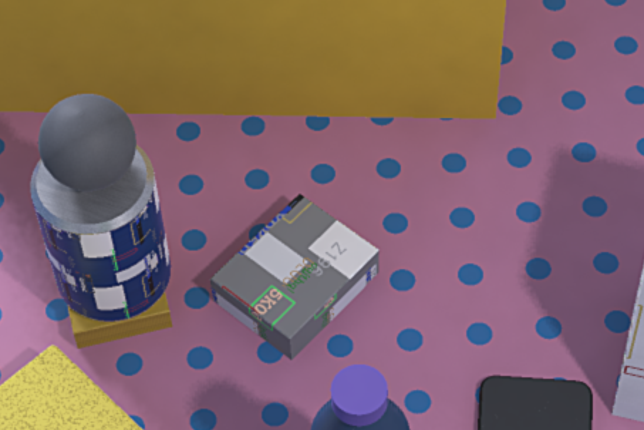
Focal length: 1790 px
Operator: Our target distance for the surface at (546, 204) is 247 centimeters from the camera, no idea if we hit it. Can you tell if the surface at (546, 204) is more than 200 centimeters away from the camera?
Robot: no
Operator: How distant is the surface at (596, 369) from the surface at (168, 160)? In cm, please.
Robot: 33 centimeters or so.
